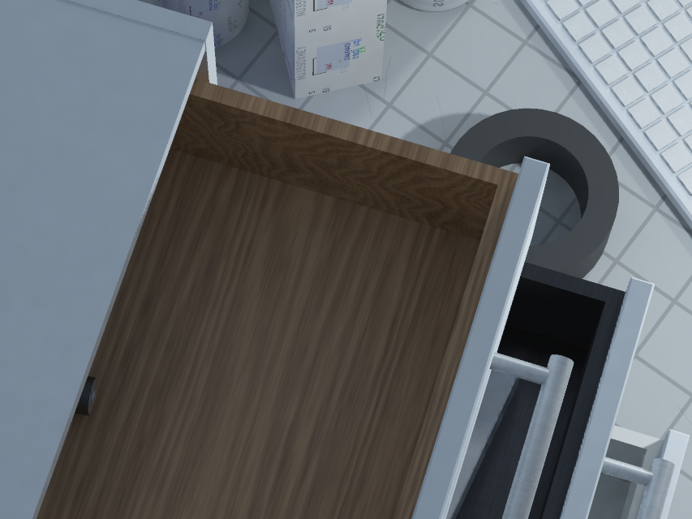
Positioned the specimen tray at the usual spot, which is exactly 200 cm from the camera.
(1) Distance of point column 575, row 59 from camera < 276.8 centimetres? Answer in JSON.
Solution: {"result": true}
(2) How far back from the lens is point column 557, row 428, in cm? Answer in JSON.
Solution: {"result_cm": 131.5}
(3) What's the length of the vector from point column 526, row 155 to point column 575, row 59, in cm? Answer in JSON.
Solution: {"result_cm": 7.8}
